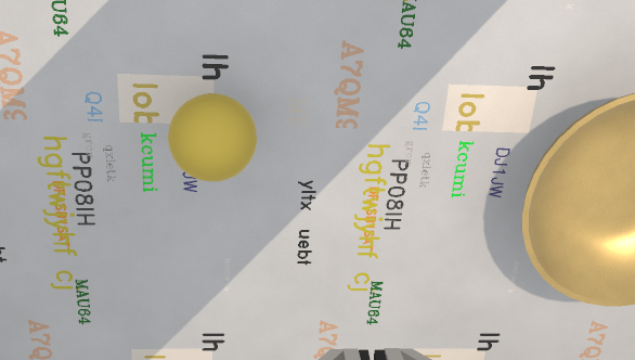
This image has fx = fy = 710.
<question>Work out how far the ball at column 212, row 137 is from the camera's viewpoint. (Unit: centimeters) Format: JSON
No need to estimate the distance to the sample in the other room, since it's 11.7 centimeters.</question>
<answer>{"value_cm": 29.8}</answer>
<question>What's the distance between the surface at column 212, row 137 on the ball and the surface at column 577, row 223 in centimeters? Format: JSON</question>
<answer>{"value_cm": 20}</answer>
